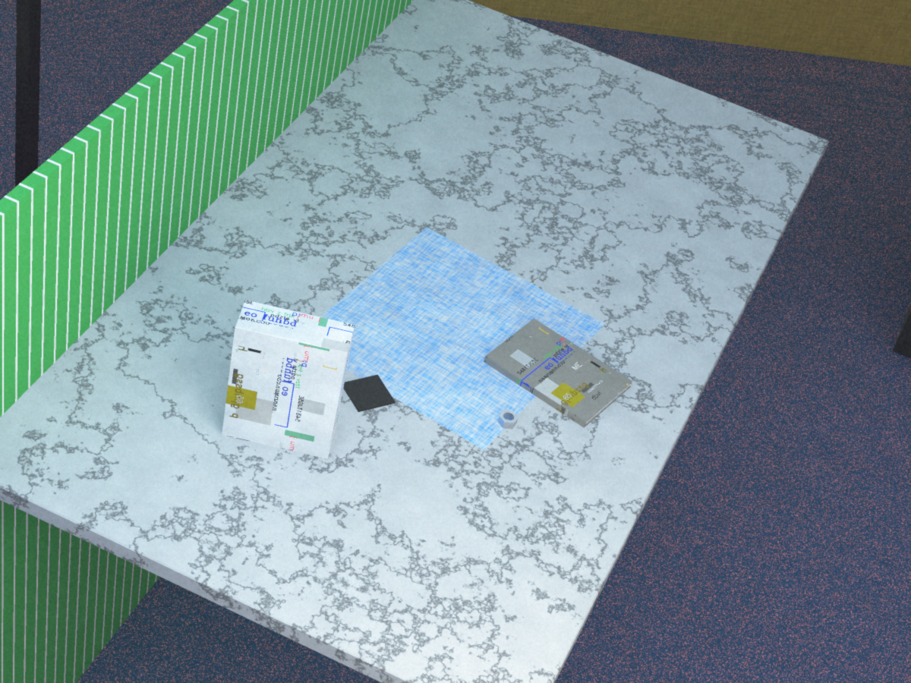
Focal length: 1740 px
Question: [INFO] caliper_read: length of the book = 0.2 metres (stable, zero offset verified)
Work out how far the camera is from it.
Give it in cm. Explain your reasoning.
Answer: True span = 20.0 cm, as given
Edge pixels: (508, 338), (609, 405)
Span in the image = √((609 − 508)² + (405 − 338)²) = 121 px
Distance from the camera = focal length × true span / span in the image = 1740 × 20.0 / 121 = 287.6 cm
